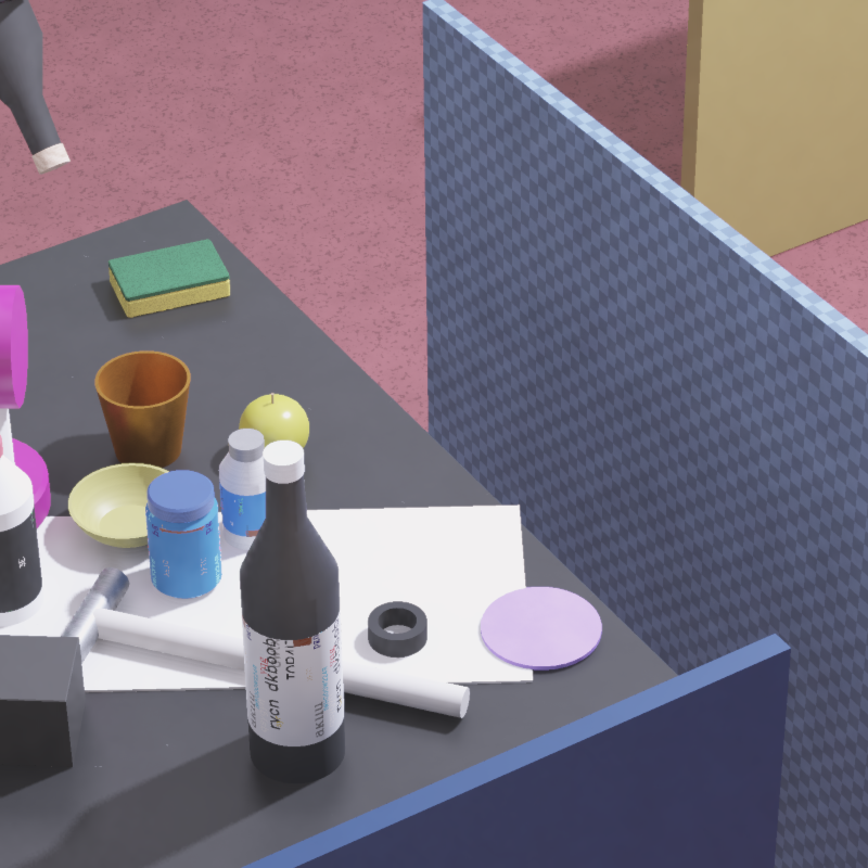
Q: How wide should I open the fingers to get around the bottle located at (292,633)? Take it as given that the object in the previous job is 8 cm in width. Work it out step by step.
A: Distance ≈ 247.2 cm
Endpoints: (242, 614), (340, 609)
Size in pixels = sqrt((340 - 242)^2 + (614 - 609)^2) = 98 px
Focal length ≈ 3250 px
Real size = distance * size in pixels / focal length = 247.2 * 98 / 3250 = 7.5 cm
